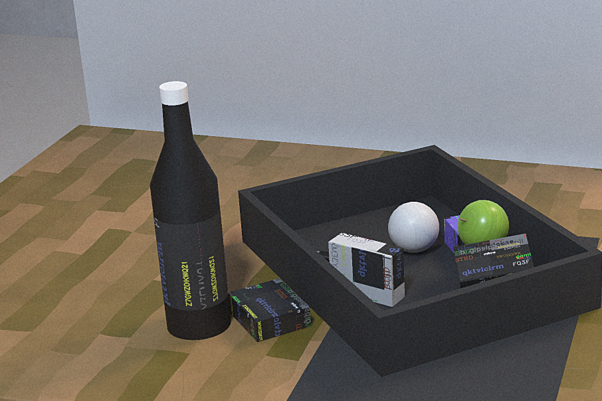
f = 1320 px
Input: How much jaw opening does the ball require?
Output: About 0.07 meters
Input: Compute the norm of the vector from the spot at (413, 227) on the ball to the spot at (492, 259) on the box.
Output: About 0.16 meters
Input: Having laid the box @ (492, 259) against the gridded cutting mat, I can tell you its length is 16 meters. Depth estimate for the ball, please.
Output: About 1.69 meters
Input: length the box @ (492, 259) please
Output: It looks closer to 0.09 meters, so I'd double-check that 16 meters.
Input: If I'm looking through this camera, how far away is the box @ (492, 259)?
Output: About 1.57 meters
